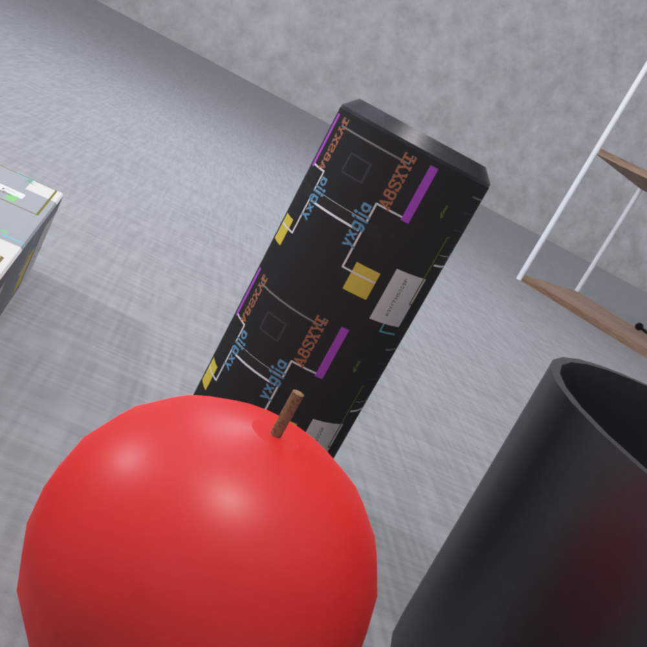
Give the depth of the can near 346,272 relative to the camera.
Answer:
24.8 centimeters
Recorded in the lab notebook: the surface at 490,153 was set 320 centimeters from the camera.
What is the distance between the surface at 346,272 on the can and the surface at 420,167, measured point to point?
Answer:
3.7 centimeters
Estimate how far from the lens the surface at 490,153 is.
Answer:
320 centimeters
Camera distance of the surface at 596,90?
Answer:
315.6 centimeters
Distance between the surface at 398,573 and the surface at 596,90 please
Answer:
318.7 centimeters
